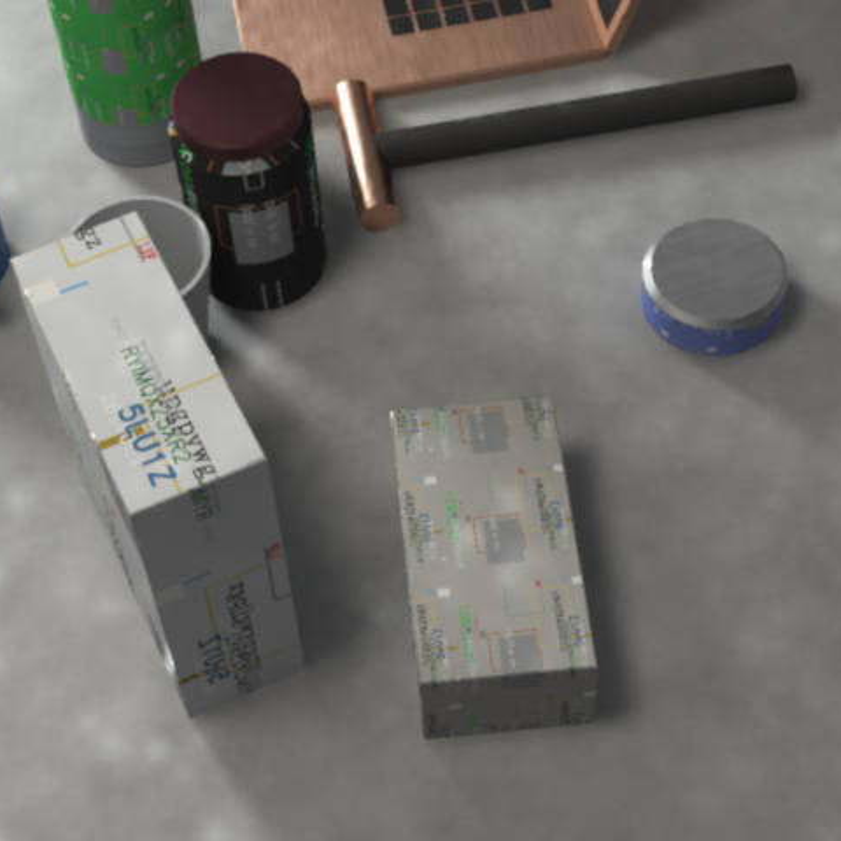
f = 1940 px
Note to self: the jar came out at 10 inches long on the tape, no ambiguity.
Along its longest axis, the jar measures 10 inches.
